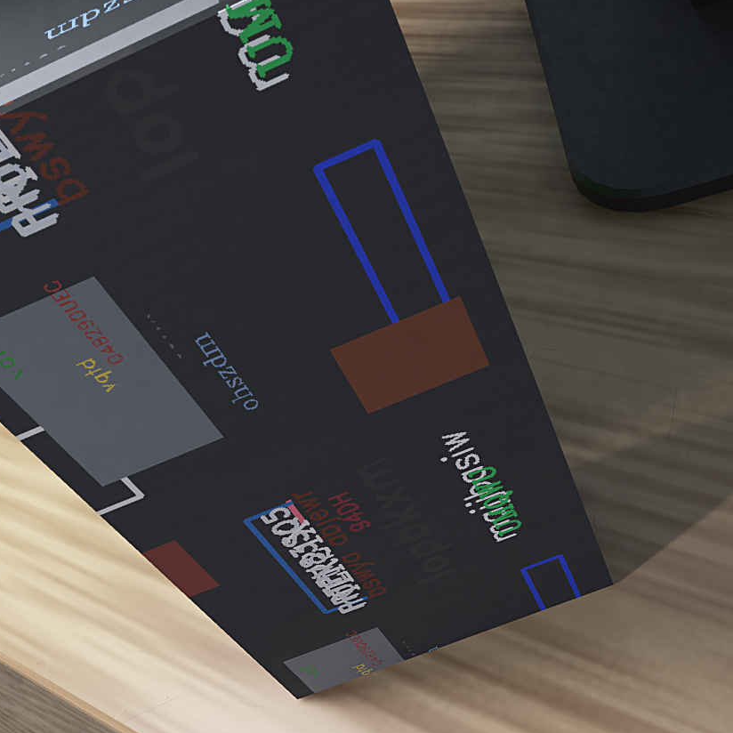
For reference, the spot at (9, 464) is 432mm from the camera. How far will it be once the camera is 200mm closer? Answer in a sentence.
That would be 232mm.

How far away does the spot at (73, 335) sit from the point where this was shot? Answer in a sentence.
The depth is 194mm.

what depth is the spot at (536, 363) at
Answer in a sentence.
It's 367mm away.

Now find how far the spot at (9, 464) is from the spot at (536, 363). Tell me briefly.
226mm

